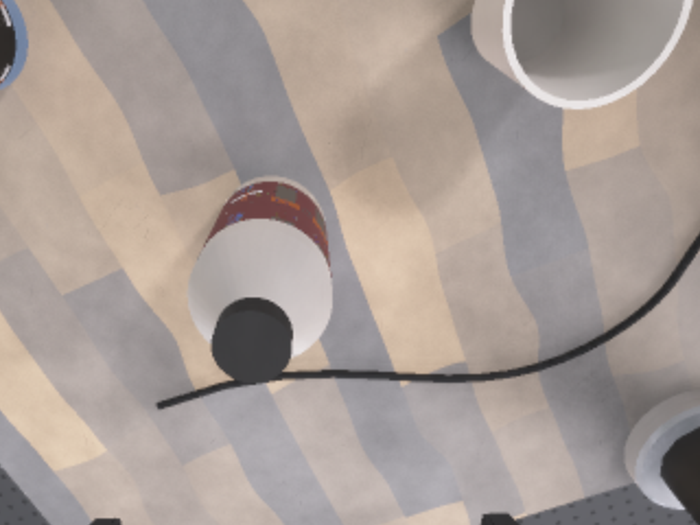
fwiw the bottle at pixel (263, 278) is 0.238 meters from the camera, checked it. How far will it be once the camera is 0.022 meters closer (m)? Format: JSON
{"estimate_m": 0.216}
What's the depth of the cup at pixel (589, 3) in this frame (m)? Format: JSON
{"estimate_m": 0.314}
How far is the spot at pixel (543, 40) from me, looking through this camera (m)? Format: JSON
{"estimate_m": 0.34}
